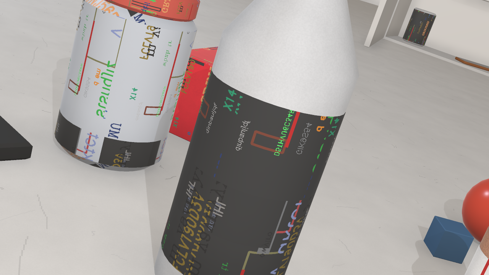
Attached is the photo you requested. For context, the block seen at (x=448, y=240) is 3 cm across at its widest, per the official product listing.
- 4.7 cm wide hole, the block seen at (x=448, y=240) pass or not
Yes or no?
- Yes.
